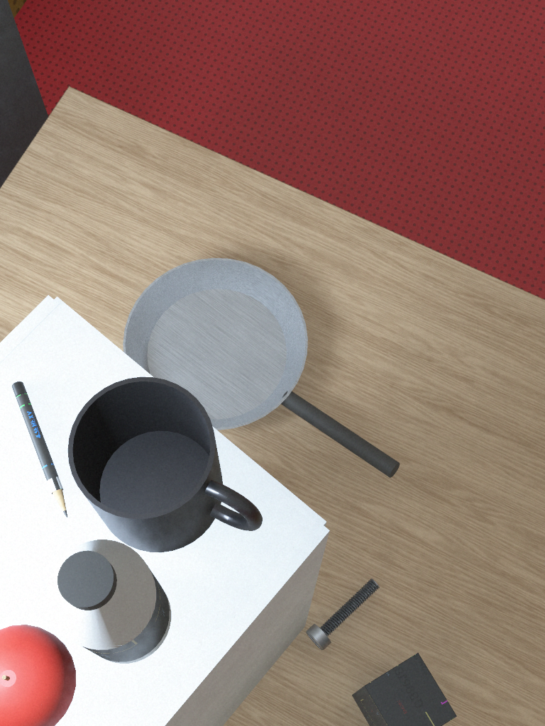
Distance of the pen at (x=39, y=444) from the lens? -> 0.77 metres
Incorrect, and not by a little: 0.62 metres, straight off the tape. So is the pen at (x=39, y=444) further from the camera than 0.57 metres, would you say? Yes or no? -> Yes
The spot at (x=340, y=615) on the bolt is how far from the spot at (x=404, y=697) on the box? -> 0.17 metres
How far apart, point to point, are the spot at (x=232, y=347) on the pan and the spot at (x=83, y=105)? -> 0.36 metres
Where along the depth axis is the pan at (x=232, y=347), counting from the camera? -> 1.17 metres
